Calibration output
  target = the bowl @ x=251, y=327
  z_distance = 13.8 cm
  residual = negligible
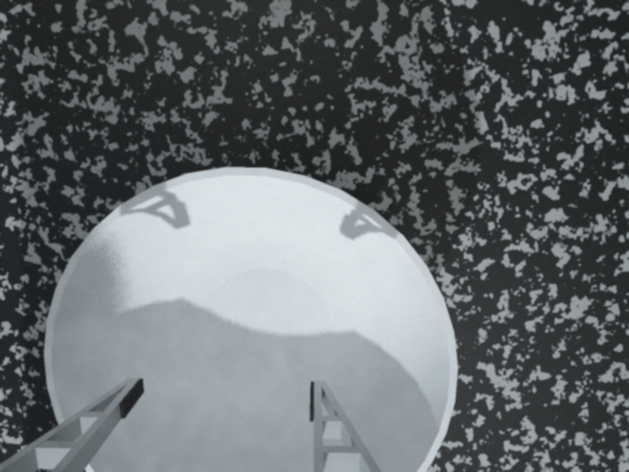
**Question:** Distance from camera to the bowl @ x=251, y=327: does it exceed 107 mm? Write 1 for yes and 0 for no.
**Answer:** 1

